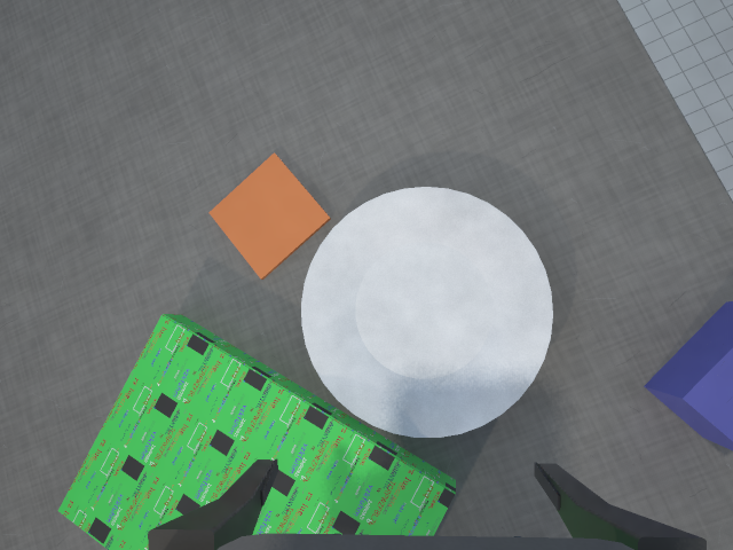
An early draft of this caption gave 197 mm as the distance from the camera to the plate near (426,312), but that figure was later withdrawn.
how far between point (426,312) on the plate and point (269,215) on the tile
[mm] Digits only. 141
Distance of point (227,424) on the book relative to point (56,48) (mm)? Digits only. 370
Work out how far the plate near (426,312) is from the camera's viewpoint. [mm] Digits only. 335
